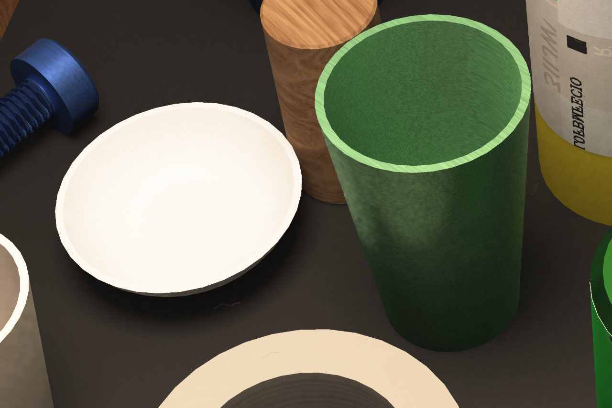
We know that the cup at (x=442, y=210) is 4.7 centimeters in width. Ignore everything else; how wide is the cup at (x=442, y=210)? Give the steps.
Actual span = 4.7 cm (given)
There's nothing to calculate: the width is 4.7 cm.
